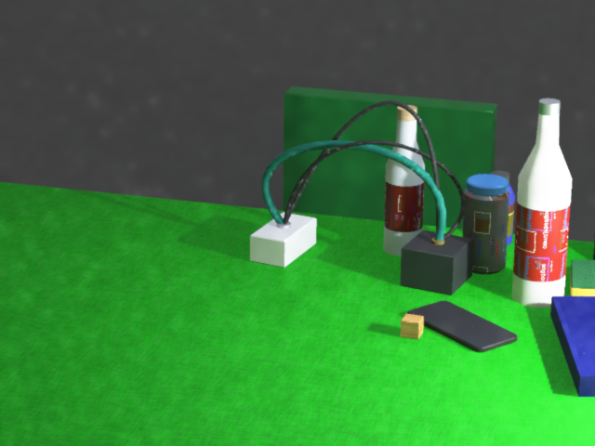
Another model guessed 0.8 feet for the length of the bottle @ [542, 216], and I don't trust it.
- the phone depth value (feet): 8.8
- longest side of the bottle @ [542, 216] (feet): 1
